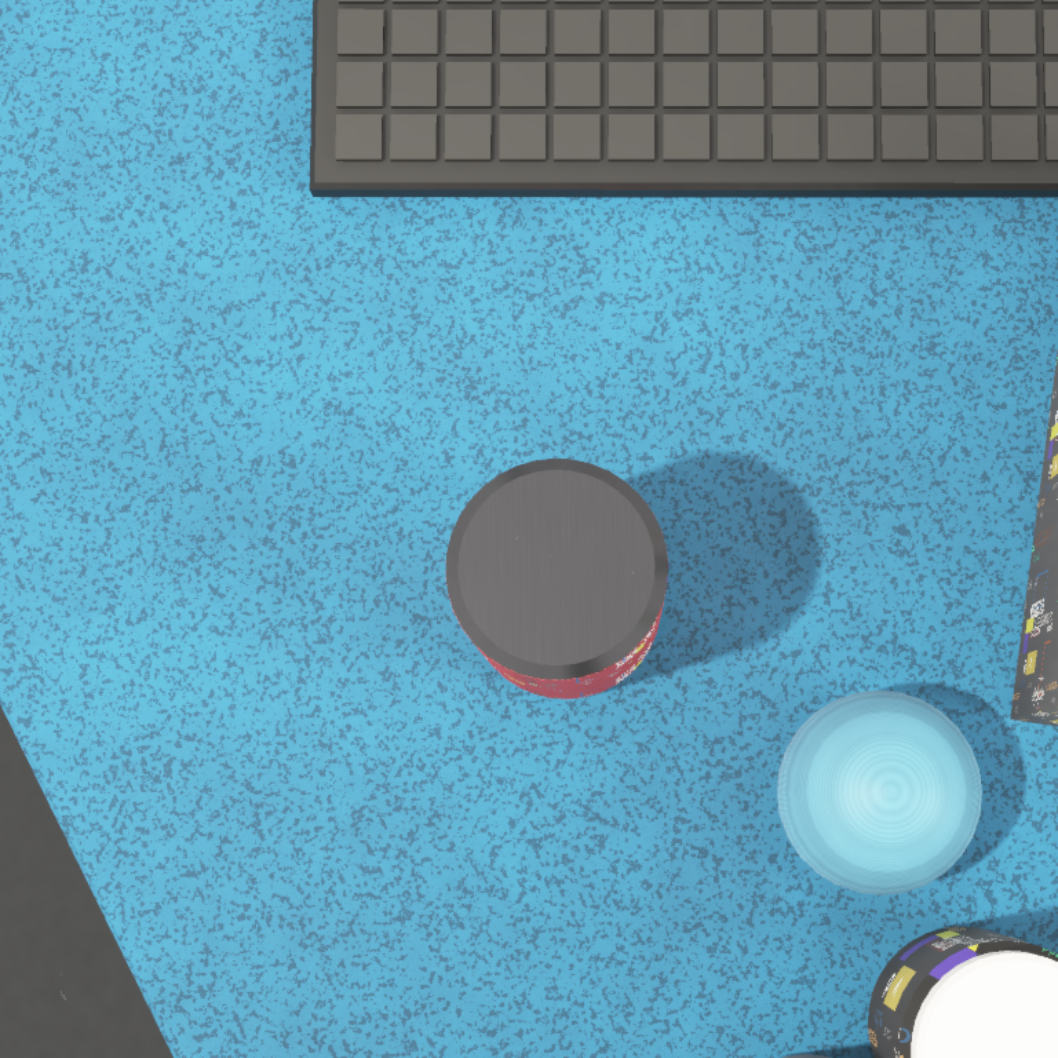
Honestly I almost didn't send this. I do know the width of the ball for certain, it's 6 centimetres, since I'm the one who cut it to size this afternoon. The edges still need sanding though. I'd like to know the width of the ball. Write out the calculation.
Actual size = 6.0 cm (as stated)
No estimate is needed, so the answer is 6.0 cm.
